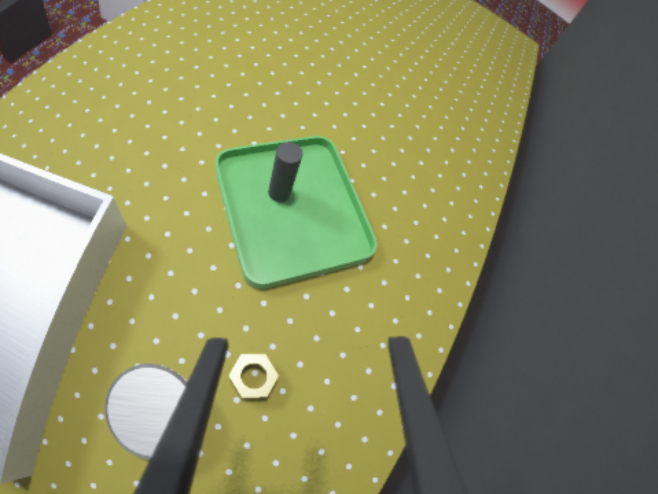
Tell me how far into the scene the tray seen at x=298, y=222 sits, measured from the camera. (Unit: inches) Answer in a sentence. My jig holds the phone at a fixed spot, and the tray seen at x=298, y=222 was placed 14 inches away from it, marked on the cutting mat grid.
Seen from the camera, the tray seen at x=298, y=222 lies at a depth of 14 inches.
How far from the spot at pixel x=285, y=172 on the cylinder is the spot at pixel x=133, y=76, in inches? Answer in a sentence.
The 3D distance between the spot at pixel x=285, y=172 on the cylinder and the spot at pixel x=133, y=76 comes to 10.3 inches.
